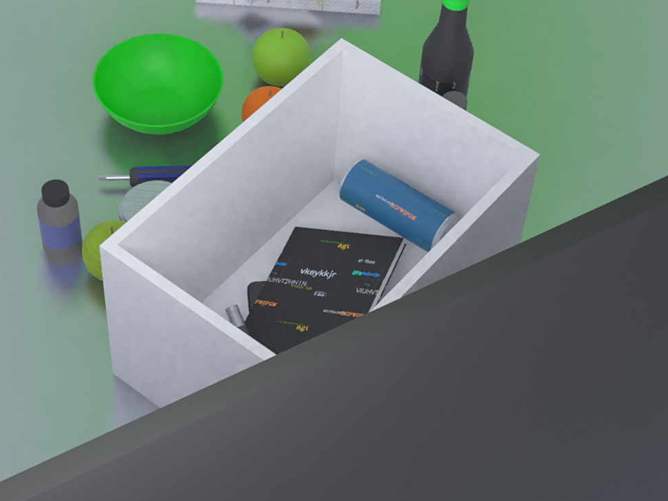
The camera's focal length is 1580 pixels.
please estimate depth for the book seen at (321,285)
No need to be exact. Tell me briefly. Relative to the camera, the book seen at (321,285) sits at a depth of 173 centimetres.
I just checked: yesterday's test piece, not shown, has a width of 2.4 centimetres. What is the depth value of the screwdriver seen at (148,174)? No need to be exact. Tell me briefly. Measured from the camera, the screwdriver seen at (148,174) is 185 centimetres away.
